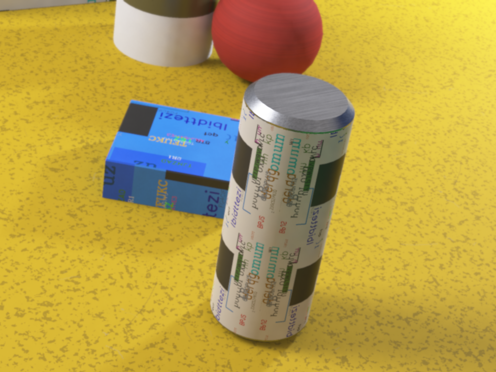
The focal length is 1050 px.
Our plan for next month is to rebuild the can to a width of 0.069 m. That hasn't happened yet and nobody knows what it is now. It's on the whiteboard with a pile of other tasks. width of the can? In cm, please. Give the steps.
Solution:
Distance ~ 51.3 cm
Edges: (227, 196), (330, 219)
Size in the image = sqrt((330 - 227)**2 + (219 - 196)**2) = 106 px
Physical size = distance * size in the image / focal length = 51.3 * 106 / 1050 = 5.2 cm
